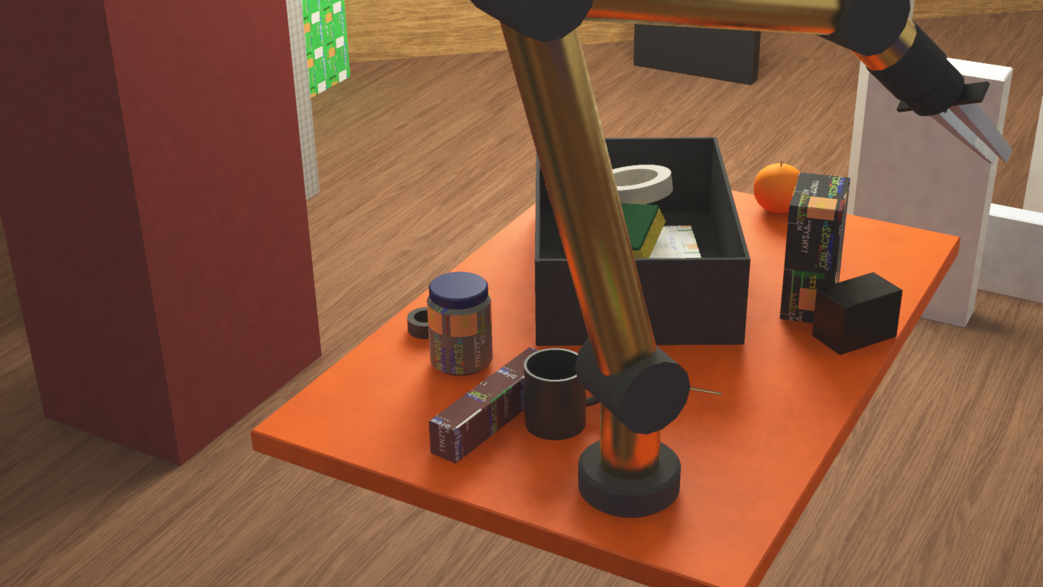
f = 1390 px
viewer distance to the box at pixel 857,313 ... 169 centimeters
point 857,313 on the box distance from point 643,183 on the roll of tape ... 35 centimeters
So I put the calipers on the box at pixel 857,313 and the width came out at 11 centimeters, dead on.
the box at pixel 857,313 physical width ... 11 centimeters
